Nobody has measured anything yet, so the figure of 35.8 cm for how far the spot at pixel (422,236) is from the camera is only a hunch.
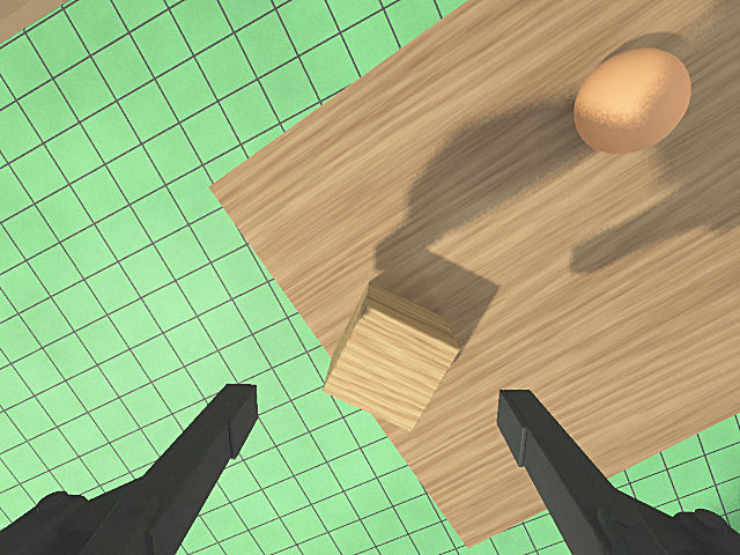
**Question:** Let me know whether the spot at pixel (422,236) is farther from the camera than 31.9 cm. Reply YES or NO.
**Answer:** NO.

